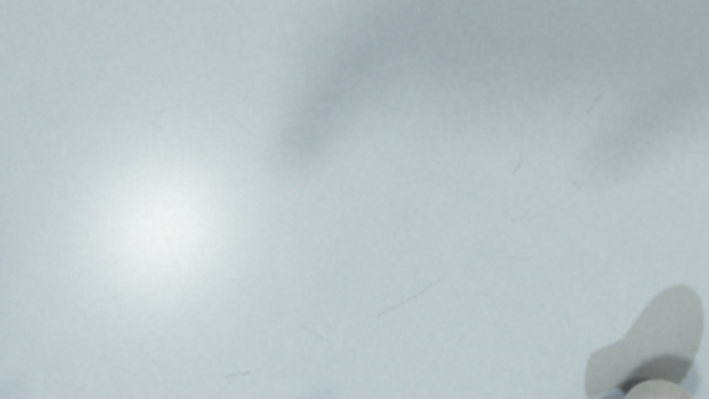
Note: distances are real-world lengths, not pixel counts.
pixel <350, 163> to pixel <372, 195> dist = 14 mm.
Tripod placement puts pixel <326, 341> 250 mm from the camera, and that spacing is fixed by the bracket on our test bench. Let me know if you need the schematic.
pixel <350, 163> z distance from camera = 230 mm.
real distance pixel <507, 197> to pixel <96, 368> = 174 mm.
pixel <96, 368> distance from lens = 253 mm.
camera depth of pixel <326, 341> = 250 mm.
